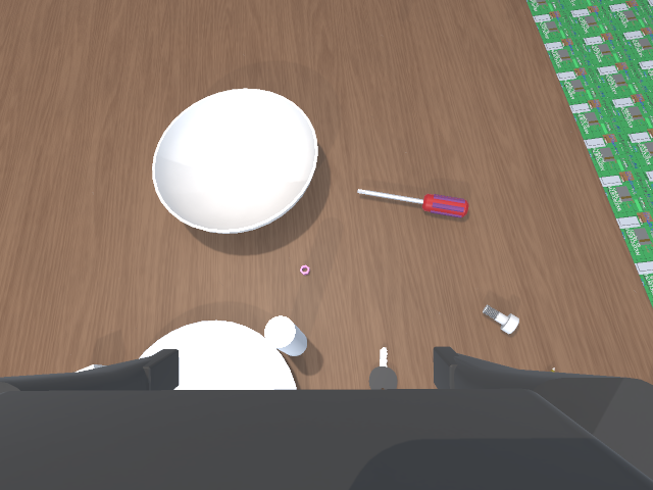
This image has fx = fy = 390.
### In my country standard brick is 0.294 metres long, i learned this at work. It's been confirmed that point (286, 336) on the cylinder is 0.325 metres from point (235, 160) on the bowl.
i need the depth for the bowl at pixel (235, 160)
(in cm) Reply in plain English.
The camera is 61.5 cm from the bowl at pixel (235, 160).

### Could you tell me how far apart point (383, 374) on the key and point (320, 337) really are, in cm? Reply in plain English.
It comes to 9.2 cm.

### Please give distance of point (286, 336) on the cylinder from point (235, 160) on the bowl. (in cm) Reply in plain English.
32.5 cm, as you mentioned.

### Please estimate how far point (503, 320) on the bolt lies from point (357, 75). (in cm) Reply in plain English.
I get 46 cm.

